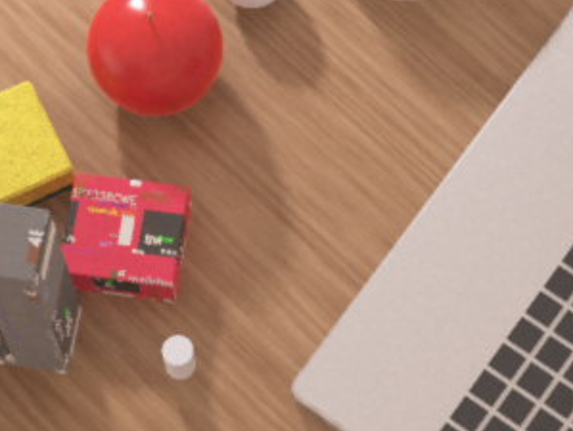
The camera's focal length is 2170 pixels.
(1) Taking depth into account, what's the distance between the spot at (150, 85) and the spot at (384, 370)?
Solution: Roughly 0.21 meters in a straight line.
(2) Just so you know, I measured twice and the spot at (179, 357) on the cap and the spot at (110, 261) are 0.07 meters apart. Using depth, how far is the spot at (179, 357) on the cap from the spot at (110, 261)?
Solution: I get 0.07 meters.
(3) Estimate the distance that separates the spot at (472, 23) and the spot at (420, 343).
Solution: Straight line: 0.21 meters.
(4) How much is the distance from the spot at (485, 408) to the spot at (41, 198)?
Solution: 0.29 meters
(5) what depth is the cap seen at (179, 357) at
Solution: Depth: 1.23 meters.
